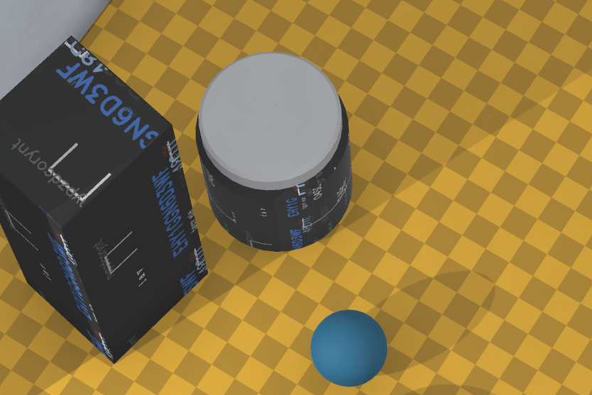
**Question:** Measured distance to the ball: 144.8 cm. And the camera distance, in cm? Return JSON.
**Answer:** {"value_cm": 144.8}

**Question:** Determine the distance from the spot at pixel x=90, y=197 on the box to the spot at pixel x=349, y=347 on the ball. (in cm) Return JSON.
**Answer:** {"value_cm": 23.7}

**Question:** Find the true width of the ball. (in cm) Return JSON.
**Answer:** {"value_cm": 4.8}

